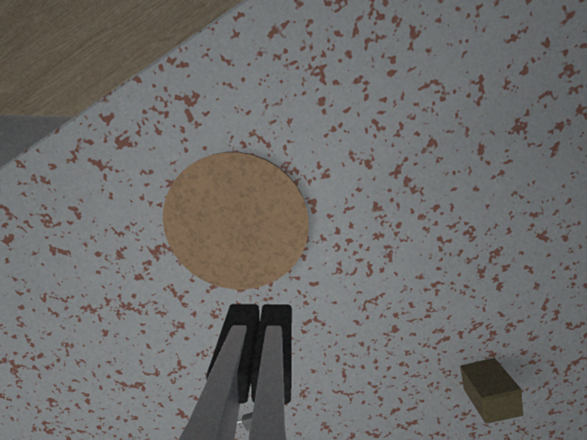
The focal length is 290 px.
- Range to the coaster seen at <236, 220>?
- The camera is 7.3 inches from the coaster seen at <236, 220>.
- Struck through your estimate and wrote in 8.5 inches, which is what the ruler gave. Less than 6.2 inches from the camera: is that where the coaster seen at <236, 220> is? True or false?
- False
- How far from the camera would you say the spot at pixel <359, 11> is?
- The depth is 7 inches.
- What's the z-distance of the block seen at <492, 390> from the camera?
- That's 9.3 inches.
